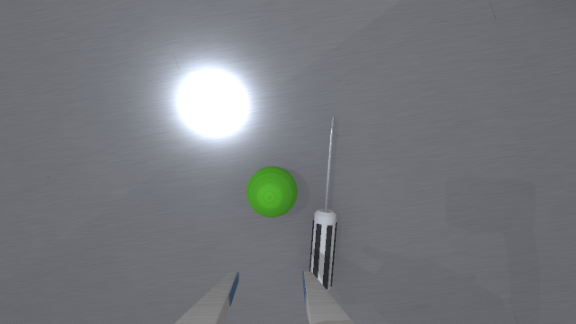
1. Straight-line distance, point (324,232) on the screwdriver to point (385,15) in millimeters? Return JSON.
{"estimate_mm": 192}
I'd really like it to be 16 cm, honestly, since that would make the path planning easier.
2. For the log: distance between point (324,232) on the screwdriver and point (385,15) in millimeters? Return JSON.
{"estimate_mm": 192}
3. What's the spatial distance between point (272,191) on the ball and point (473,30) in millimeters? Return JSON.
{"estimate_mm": 217}
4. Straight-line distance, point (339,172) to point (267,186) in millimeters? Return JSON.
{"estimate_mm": 74}
